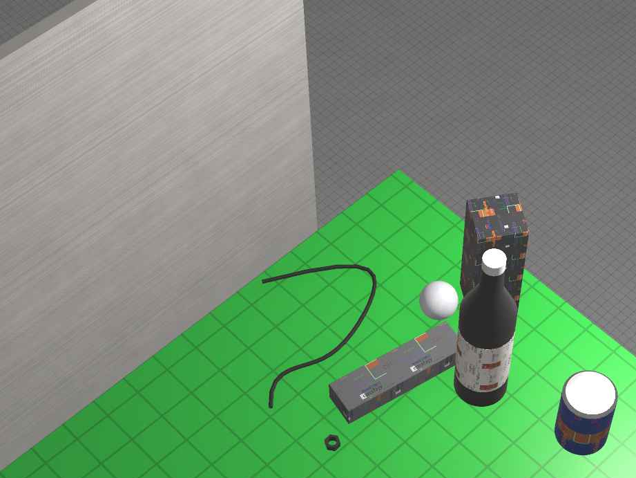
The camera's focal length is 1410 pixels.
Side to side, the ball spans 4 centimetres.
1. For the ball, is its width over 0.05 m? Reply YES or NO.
NO
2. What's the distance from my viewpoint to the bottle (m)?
1.32 m
